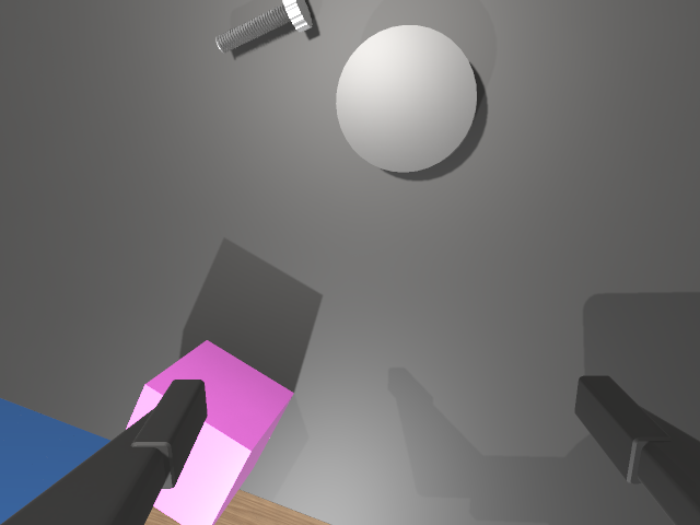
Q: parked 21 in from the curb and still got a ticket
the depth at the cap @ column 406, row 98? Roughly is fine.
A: 8 in
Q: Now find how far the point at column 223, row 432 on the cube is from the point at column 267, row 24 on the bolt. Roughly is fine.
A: 7 in
